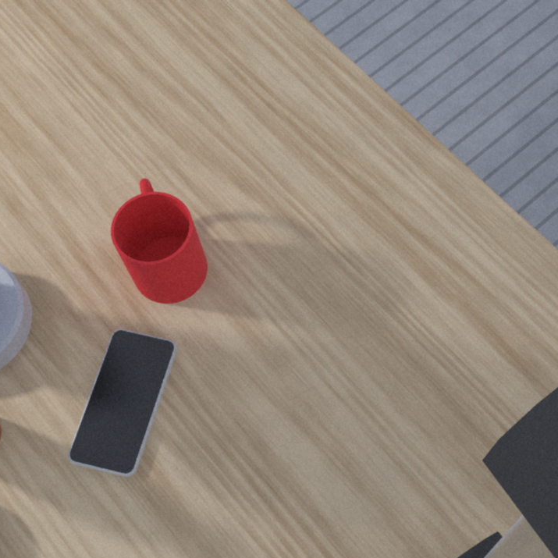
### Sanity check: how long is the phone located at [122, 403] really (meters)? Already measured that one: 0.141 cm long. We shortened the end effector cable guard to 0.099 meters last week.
Roughly 0.141 meters. The 0.141 cm figure must have the wrong number or unit.

